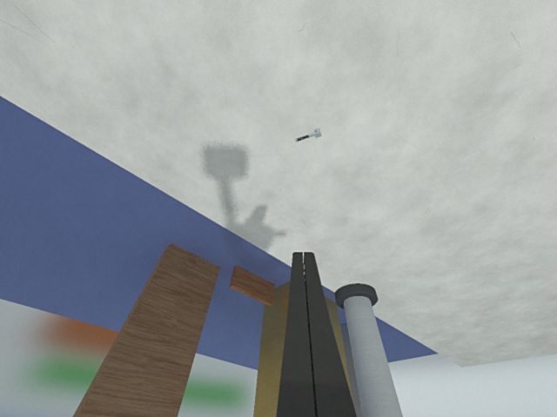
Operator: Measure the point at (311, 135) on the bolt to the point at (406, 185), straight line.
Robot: 6 inches
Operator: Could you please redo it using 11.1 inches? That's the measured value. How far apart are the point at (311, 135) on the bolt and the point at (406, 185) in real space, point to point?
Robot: 11.1 inches
